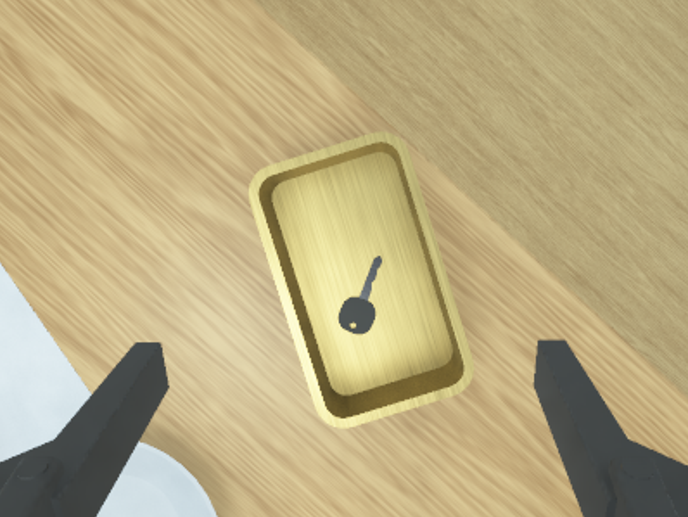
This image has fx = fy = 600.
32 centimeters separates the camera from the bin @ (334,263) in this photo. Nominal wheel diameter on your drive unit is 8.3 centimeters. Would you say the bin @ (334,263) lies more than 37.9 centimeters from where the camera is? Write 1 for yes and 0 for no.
0
